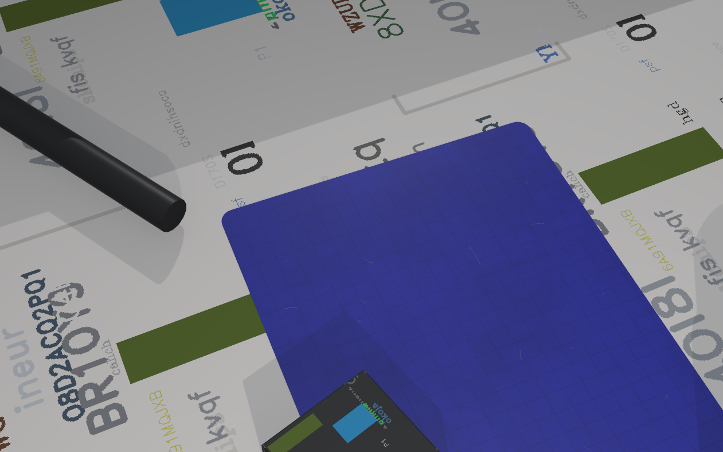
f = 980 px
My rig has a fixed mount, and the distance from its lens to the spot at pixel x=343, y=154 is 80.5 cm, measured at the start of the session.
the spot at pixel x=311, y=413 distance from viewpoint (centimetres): 63.3
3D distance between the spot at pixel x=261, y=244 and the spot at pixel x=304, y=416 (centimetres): 16.6
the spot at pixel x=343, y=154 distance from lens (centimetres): 80.5
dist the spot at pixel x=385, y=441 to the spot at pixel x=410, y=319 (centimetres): 11.5
